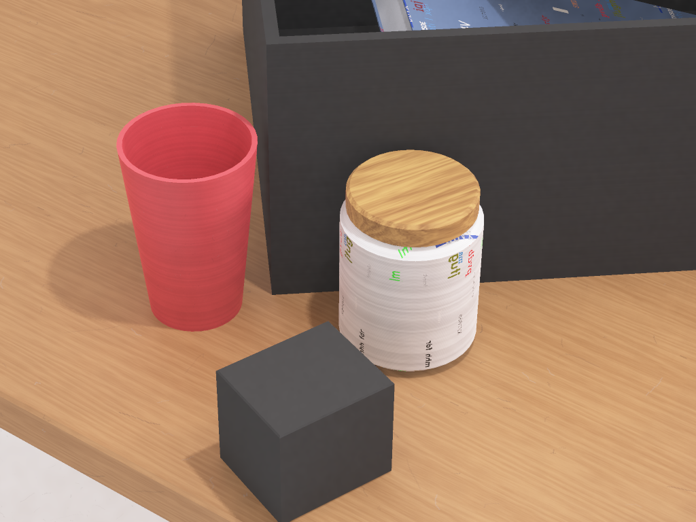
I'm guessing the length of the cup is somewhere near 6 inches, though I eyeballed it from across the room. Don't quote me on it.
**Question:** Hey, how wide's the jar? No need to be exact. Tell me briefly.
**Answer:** The jar measures 3 inches across.

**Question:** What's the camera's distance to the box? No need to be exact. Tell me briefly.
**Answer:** The camera sees the box at a depth of 33 inches.

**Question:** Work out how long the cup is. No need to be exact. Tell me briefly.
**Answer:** The span of the cup along its longest direction is 5 inches.

